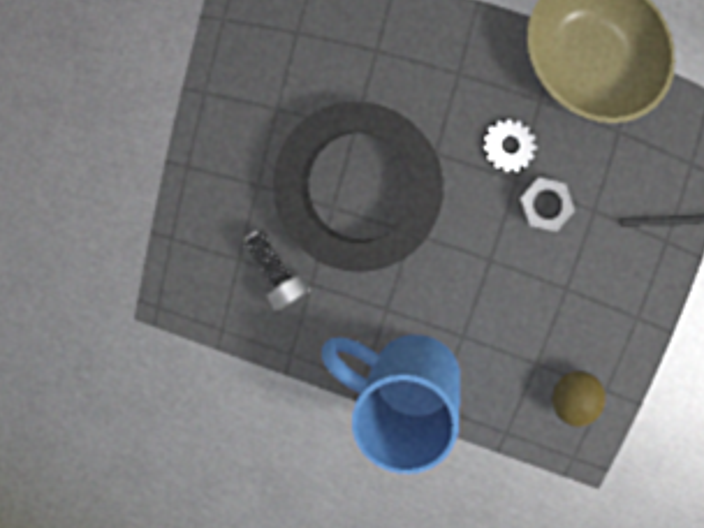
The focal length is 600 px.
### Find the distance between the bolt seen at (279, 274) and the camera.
About 42.2 cm.

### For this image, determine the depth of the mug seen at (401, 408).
About 43.9 cm.

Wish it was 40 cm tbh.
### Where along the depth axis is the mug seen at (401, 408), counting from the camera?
About 43.9 cm.

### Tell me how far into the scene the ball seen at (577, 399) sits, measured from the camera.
About 38 cm.

